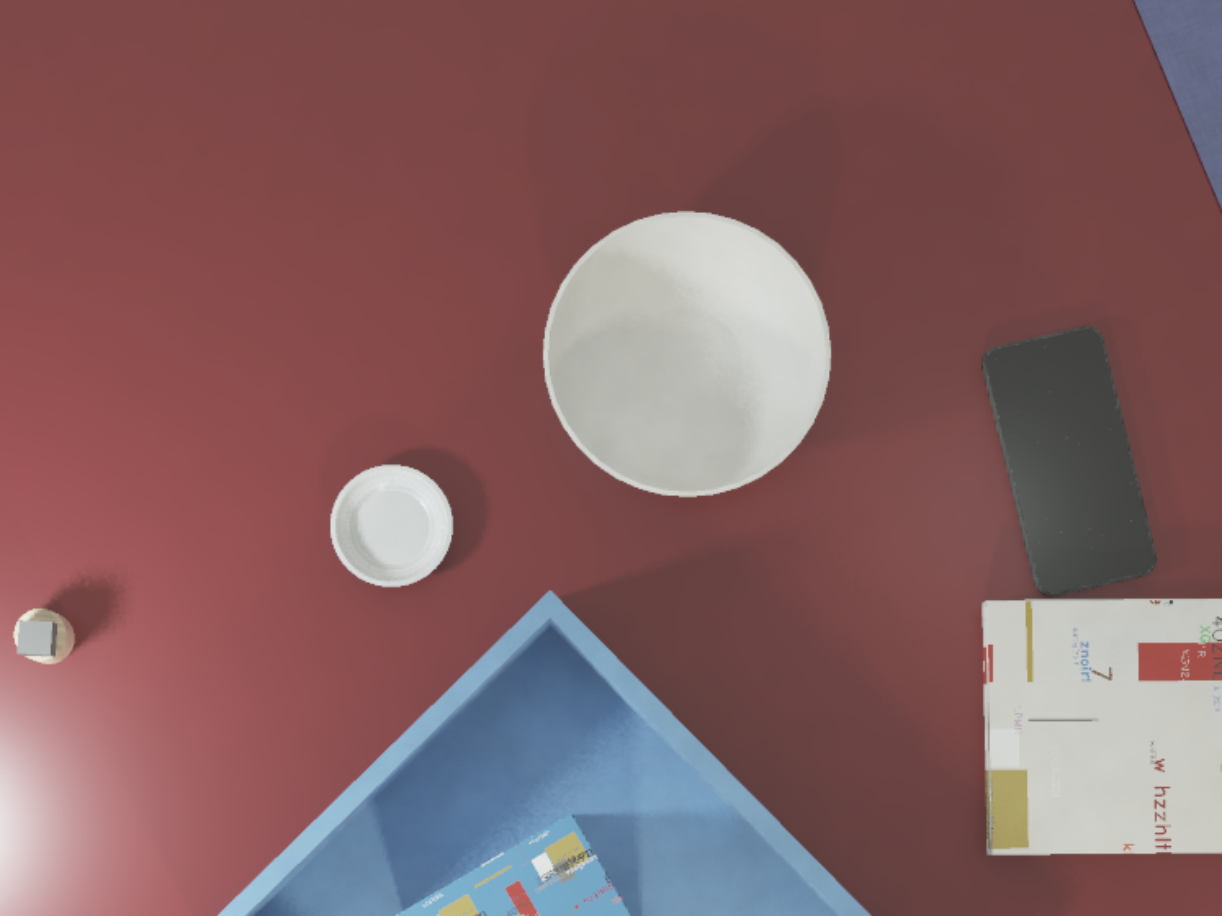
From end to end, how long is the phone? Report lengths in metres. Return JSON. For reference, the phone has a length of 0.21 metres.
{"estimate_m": 0.21}
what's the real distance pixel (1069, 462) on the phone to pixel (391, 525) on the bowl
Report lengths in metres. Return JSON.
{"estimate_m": 0.56}
